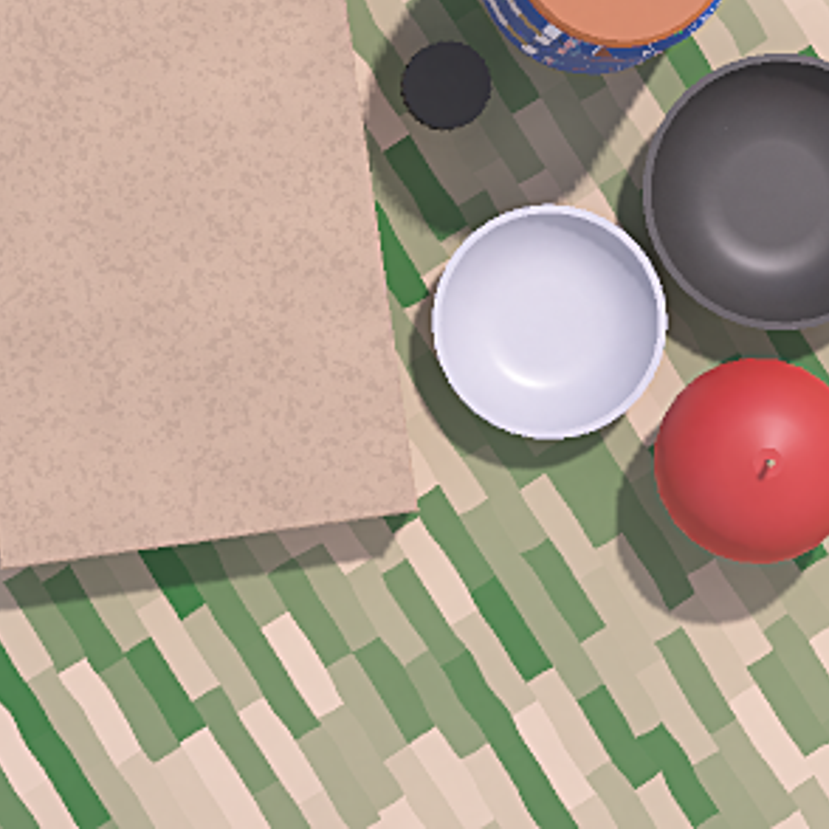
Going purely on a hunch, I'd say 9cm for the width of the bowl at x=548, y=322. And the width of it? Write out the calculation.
Distance ≈ 226.8 cm
Opposite edges: (432, 322), (664, 322)
Size in pixels = 664 - 432 = 232 px
Focal length ≈ 5910 px
Physical size = distance × size in pixels / focal length = 226.8 × 232 / 5910 = 8.9 cm
